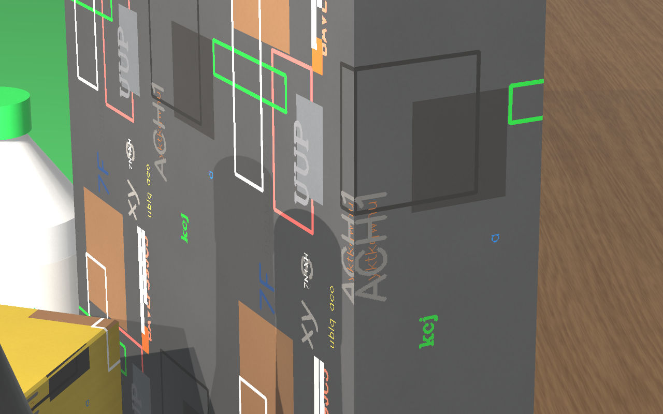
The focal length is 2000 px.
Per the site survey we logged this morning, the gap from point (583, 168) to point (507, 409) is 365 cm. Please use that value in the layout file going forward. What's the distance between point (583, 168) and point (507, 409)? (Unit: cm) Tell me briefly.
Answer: Straight line: 365 cm.
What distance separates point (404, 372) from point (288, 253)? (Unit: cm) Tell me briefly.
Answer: 5.5 cm
